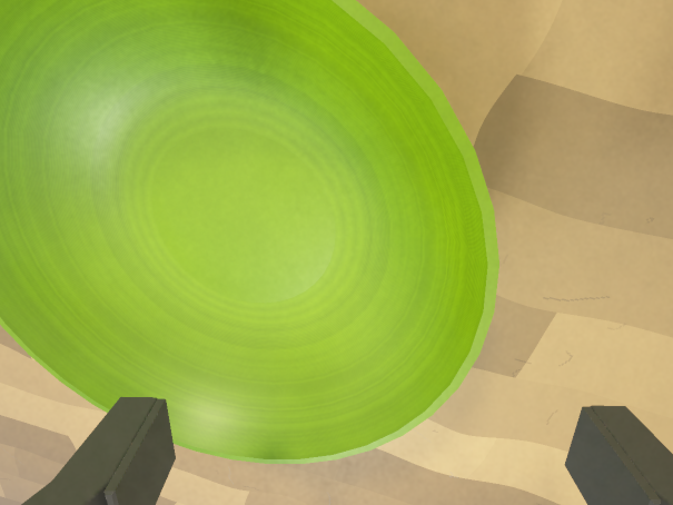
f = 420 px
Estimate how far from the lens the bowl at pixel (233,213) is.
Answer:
16.8 cm
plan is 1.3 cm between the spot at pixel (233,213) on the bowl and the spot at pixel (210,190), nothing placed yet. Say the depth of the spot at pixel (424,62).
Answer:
13.2 cm
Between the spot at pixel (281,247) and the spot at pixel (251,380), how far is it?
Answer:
6.6 cm
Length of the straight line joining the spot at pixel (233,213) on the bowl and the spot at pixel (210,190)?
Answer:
1.2 cm
